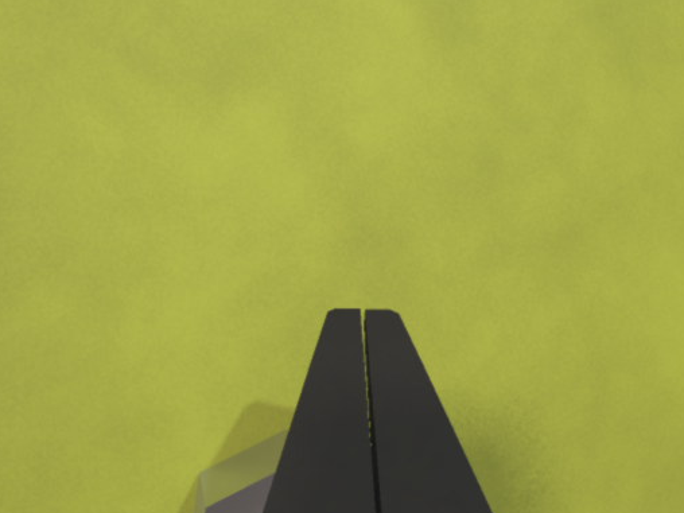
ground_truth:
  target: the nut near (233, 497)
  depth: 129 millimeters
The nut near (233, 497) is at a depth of 129 millimeters.
